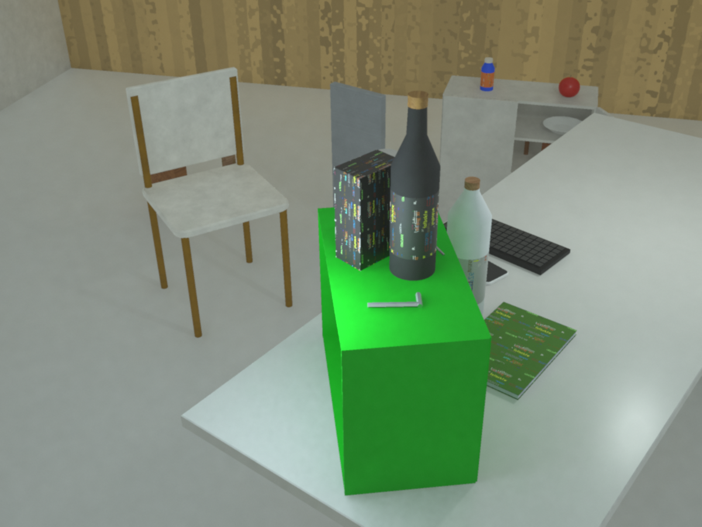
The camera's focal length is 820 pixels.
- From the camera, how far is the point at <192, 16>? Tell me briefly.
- 5.2 m from the camera.
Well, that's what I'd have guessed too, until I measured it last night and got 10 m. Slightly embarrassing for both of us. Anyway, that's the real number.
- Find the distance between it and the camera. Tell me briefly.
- The depth is 10 m.
